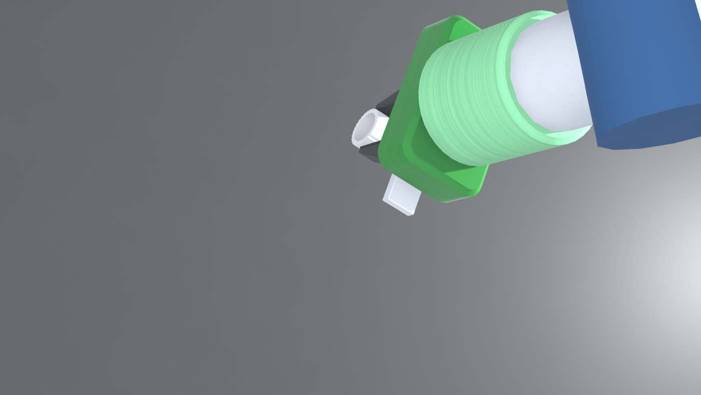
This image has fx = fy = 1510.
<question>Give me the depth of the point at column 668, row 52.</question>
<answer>approximately 62.8 centimetres</answer>
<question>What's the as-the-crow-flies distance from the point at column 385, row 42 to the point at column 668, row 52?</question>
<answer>approximately 61 centimetres</answer>
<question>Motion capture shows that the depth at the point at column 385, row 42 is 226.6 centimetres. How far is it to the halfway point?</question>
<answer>113.3 centimetres</answer>
